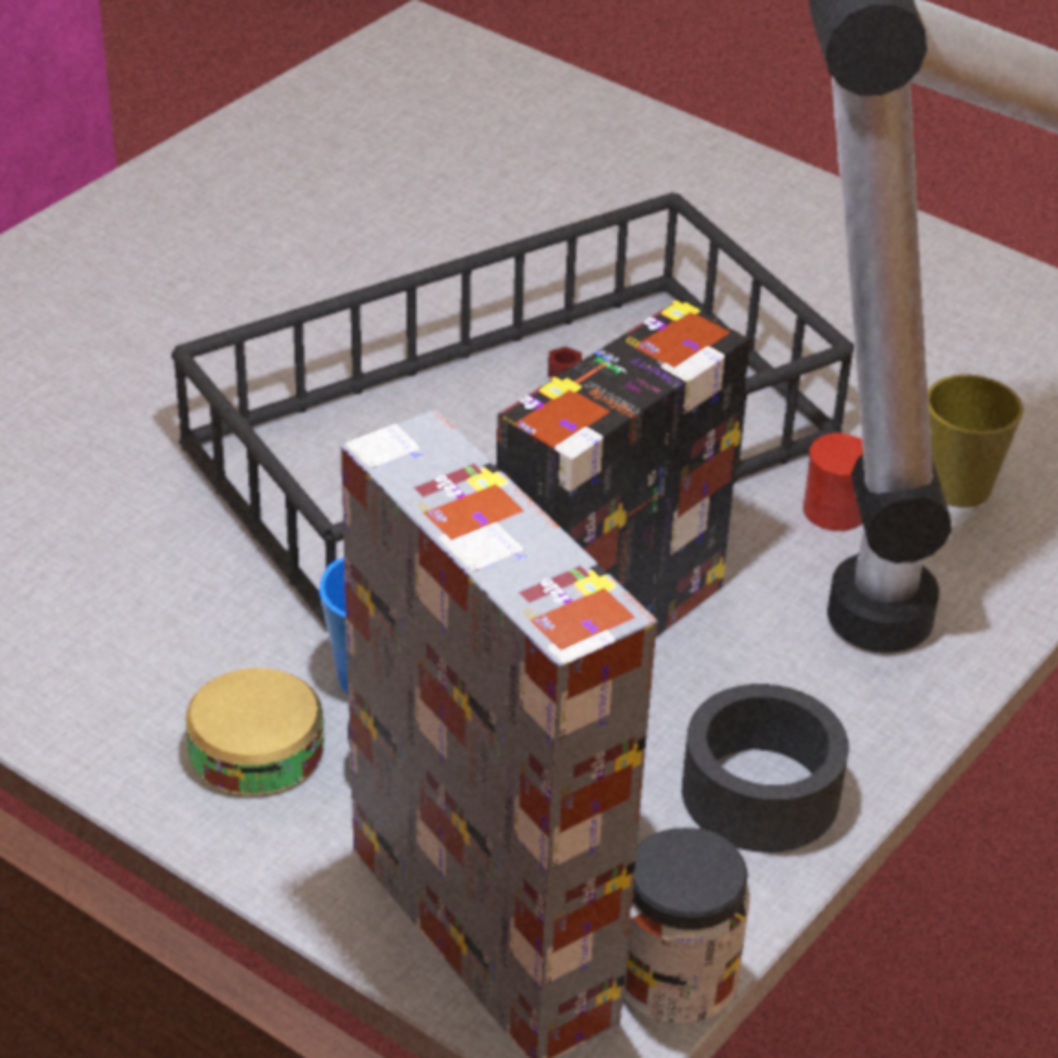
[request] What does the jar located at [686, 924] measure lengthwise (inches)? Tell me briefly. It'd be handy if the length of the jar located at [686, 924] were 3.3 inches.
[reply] close to 4.3 inches
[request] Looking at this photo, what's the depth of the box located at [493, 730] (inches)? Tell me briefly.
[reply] 47.2 inches.
